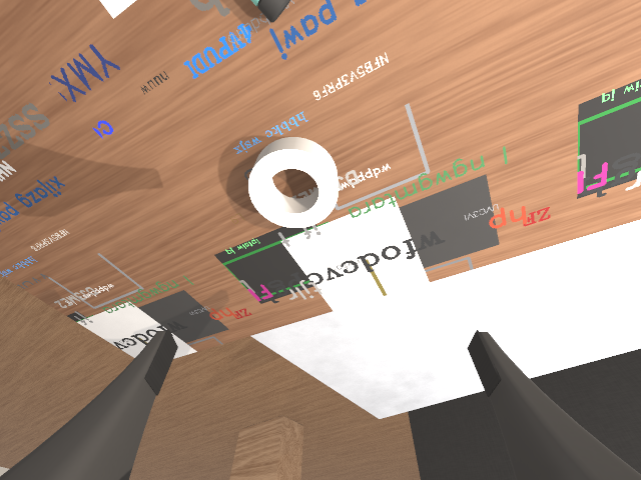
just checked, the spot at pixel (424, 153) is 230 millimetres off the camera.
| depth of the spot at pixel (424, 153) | 230 millimetres |
